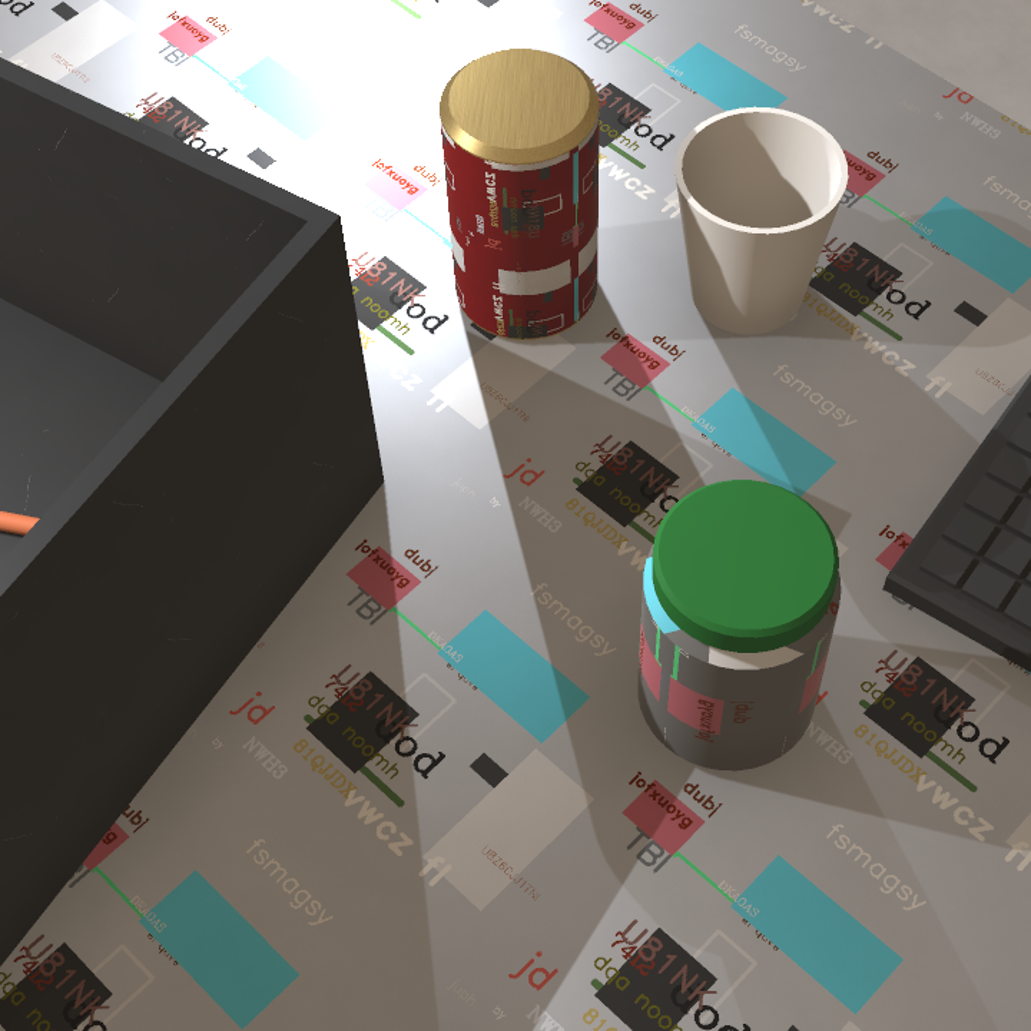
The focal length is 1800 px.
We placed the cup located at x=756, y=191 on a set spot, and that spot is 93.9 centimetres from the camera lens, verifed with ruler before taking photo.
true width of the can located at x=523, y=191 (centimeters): 7.3
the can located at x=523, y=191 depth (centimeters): 84.4
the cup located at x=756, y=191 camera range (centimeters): 93.9
